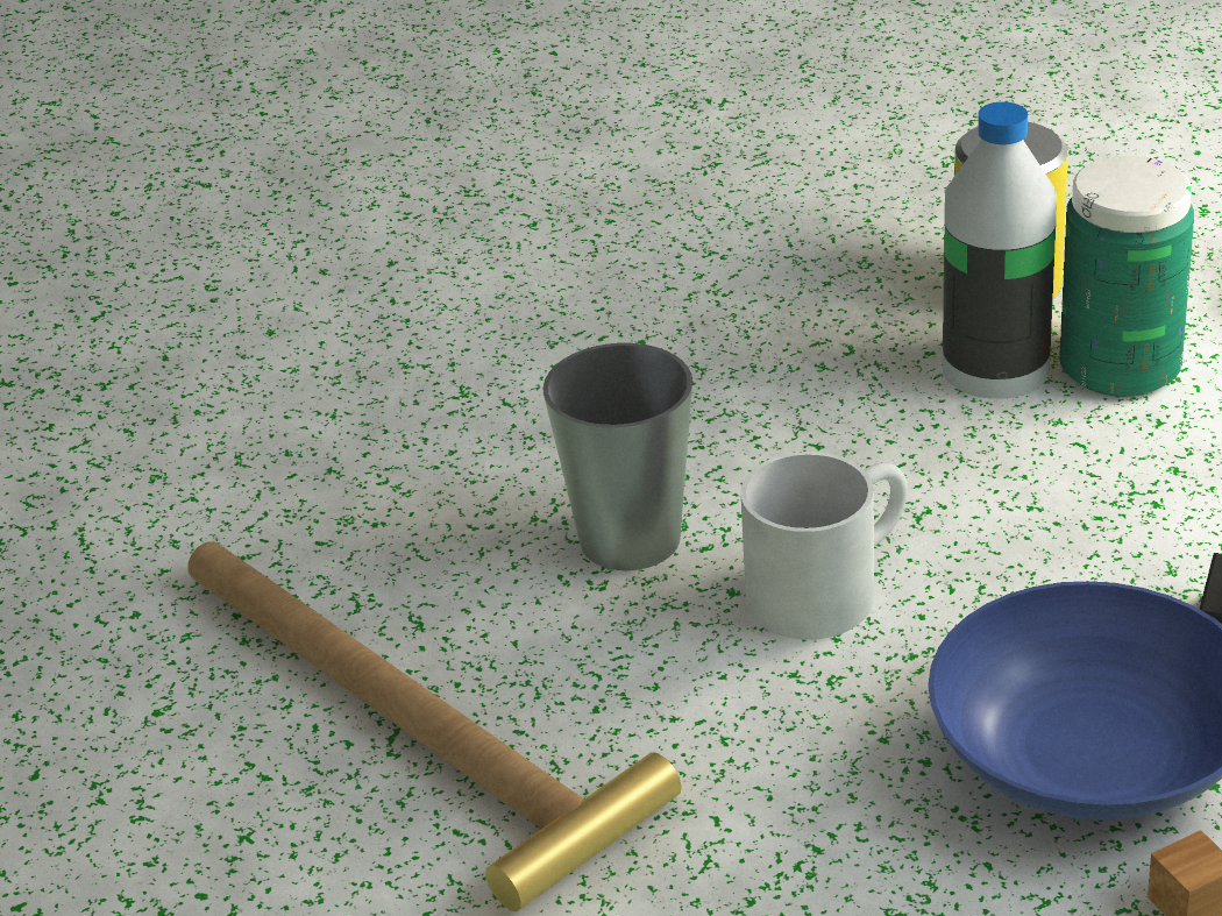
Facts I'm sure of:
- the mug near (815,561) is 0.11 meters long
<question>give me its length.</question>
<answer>0.11 meters</answer>
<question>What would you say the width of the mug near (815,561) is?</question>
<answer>Around 0.08 meters</answer>
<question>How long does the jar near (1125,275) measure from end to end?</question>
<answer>Around 0.16 meters</answer>
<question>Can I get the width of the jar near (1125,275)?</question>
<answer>Around 0.08 meters</answer>
